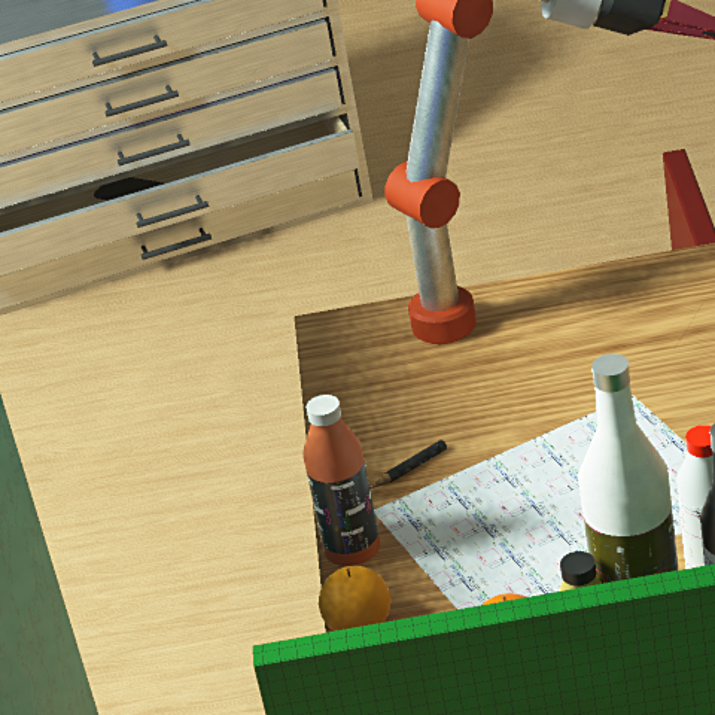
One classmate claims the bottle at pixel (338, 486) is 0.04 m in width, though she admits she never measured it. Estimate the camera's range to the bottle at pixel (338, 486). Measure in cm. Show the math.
Actual size ~ 5.4 cm
Edge pixels: (310, 485), (367, 474)
Size in pixels = sqrt((367 - 310)**2 + (485 - 474)**2) = 58 px
Focal length ~ 2390 px
Depth = focal length * actual size / size in pixels = 2390 * 5.4 / 58 = 222.5 cm
